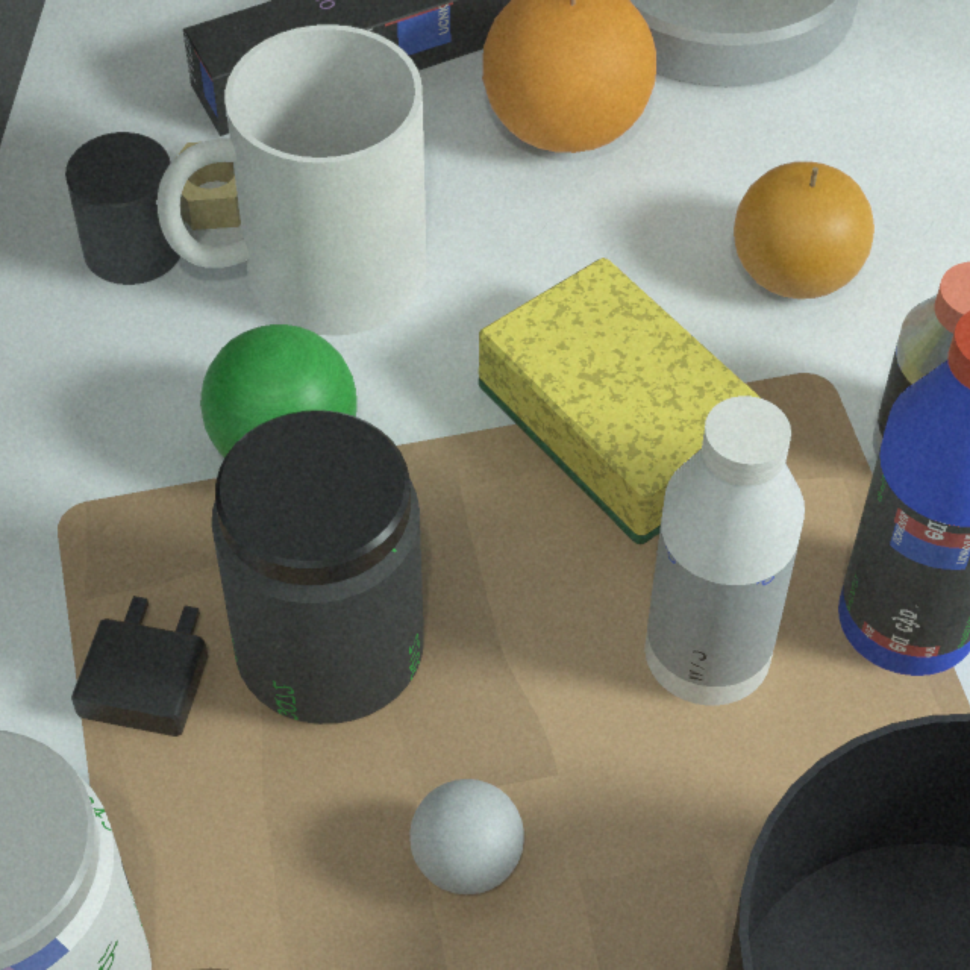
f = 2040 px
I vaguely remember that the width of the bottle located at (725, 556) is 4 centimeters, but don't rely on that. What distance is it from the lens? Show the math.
True span ≈ 5.0 cm
Edge pixels: (659, 539), (793, 562)
Span in pixels = √((793 - 659)² + (562 - 539)²) = 136 px
Distance = focal length × true span / span in pixels = 2040 × 5.0 / 136 = 75.0 cm
